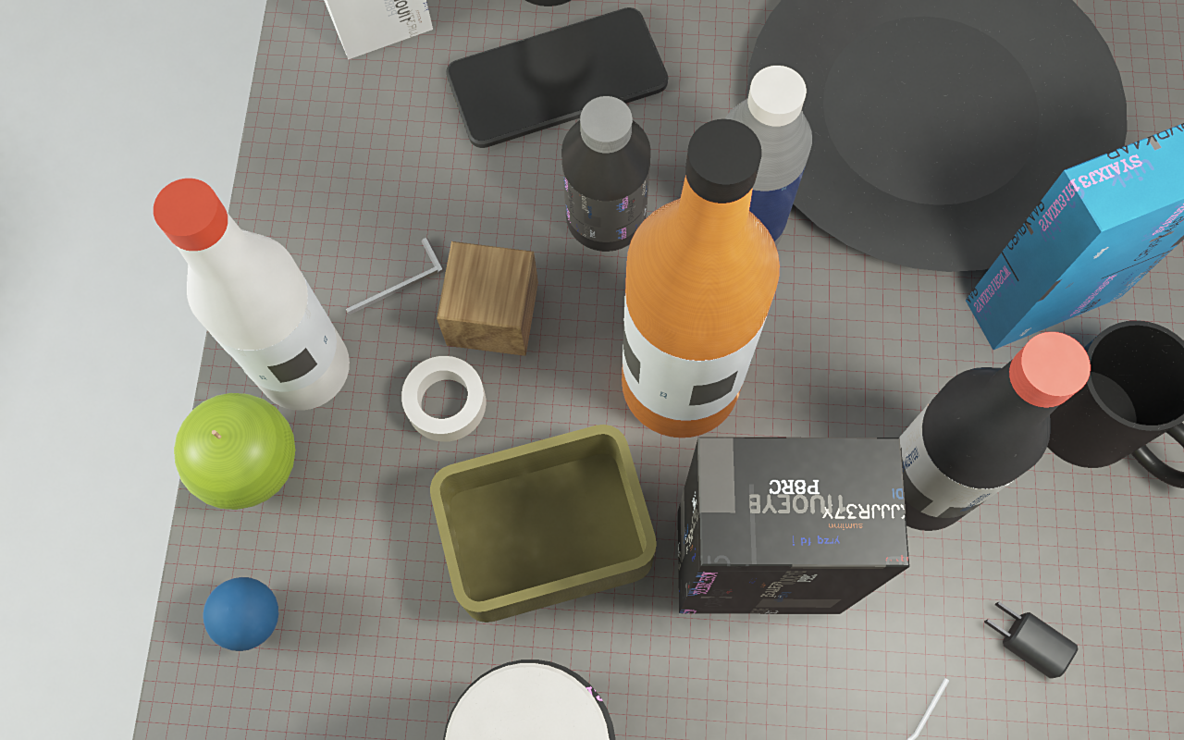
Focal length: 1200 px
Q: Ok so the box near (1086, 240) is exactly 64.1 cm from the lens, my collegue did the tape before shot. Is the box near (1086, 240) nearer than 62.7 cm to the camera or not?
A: No
